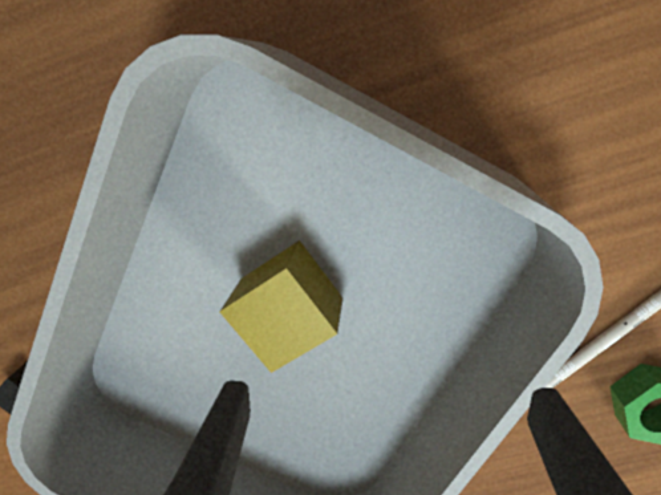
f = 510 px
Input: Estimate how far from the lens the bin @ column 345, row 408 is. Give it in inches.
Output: Somewhere near 12.4 inches.
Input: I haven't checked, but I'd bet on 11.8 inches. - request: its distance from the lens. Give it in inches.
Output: I'd say 12.4 inches.
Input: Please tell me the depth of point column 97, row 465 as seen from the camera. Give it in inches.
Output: Estimated at 11.5 inches.
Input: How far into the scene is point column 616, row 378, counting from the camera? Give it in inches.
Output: Roughly 11.6 inches.
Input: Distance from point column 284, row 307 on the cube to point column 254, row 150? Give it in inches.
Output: Just about 3.2 inches.
